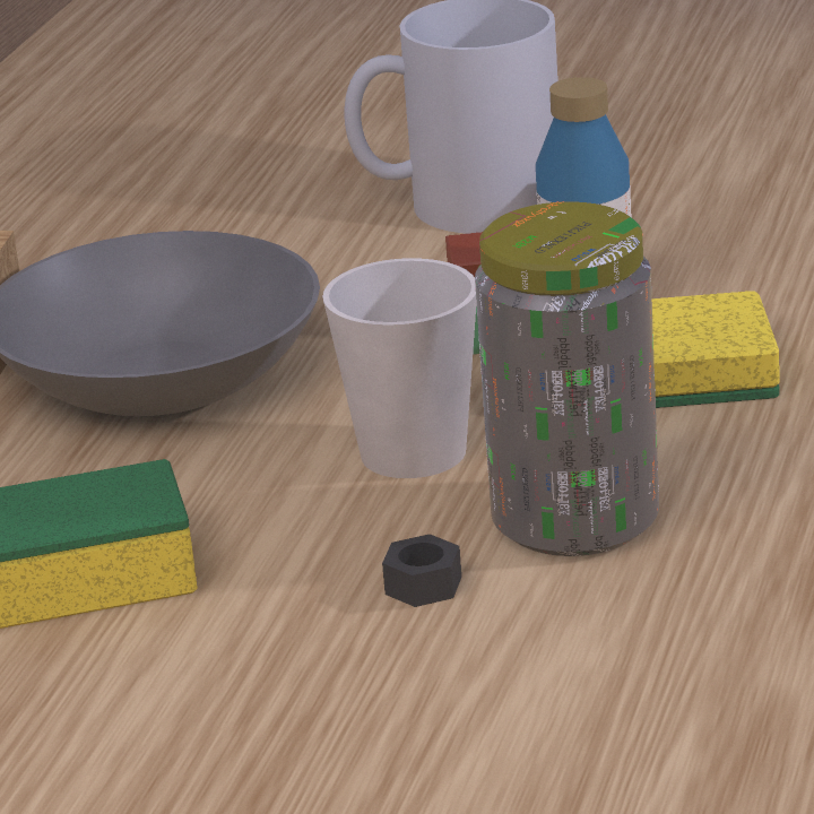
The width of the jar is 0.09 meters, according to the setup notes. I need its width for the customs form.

The width of the jar is 0.09 meters.

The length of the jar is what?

The longest visible dimension of the jar is 0.19 meters.

